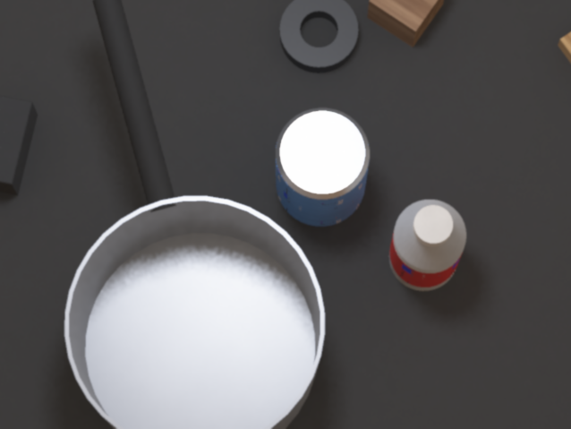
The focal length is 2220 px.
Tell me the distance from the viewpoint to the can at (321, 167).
About 1.74 meters.
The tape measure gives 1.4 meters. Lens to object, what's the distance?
The depth is 1.4 meters.
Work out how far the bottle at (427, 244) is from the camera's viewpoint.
Depth: 1.38 meters.
